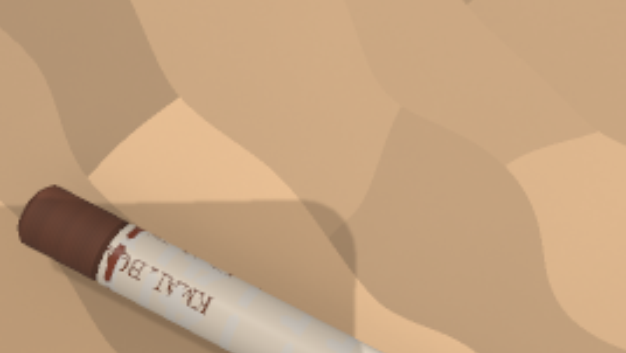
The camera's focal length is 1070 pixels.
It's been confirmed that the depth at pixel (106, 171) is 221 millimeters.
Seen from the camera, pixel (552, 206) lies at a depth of 197 millimeters.
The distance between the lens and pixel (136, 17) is 215 millimeters.
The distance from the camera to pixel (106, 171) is 221 millimeters.
